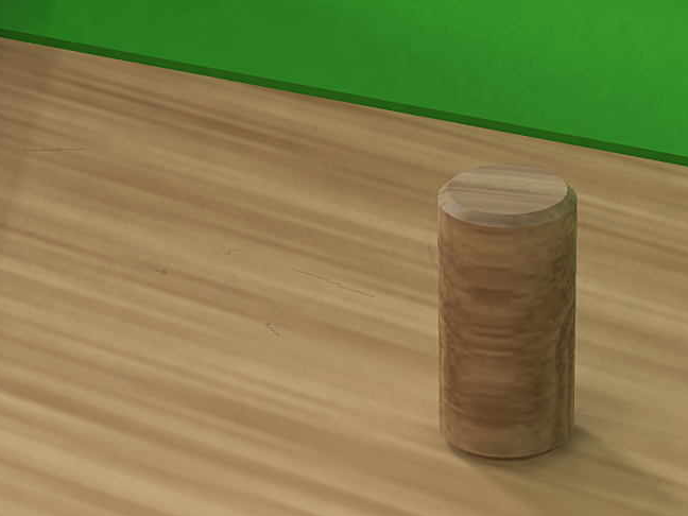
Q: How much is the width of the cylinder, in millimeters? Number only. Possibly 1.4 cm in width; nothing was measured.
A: 19
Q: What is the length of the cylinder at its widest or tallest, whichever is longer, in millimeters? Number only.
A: 41
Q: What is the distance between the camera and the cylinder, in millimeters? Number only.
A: 476
